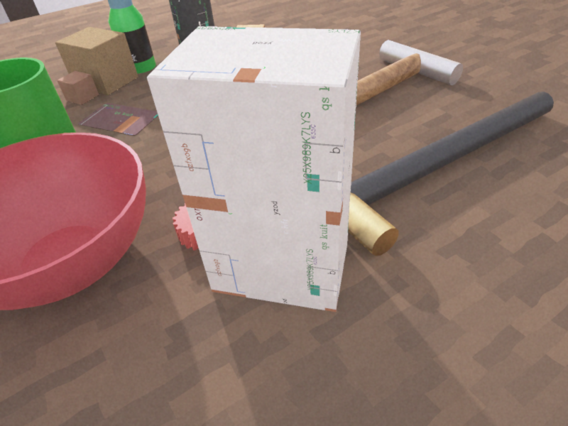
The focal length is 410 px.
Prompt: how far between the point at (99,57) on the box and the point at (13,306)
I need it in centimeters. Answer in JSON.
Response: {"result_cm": 37.1}

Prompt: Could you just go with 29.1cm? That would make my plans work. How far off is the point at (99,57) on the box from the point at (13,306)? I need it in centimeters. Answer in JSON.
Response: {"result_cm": 37.1}

